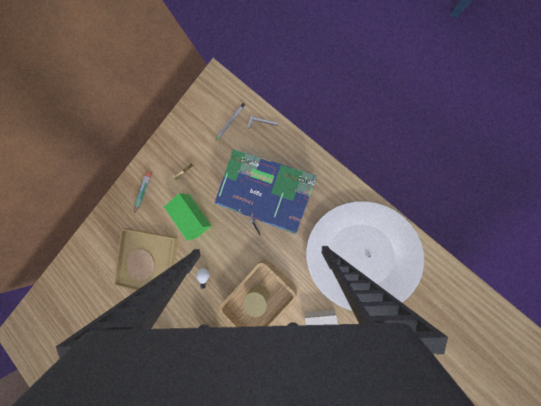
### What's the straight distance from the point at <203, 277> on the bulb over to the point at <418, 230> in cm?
around 50.4 centimeters

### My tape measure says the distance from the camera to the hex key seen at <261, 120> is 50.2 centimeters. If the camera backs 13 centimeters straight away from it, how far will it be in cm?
63.2 centimeters

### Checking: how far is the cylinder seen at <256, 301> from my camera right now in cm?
around 45 centimeters

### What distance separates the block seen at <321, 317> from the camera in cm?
around 44.2 centimeters

